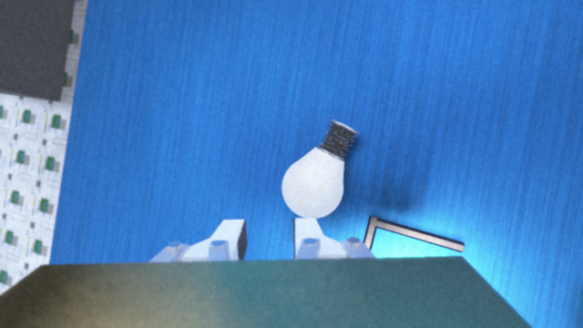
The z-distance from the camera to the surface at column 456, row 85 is 16.8 cm.
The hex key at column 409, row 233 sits 16.8 cm from the camera.
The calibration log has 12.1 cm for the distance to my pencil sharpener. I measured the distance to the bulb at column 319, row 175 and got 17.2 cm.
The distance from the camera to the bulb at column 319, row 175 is 17.2 cm.
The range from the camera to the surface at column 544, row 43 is 17.1 cm.
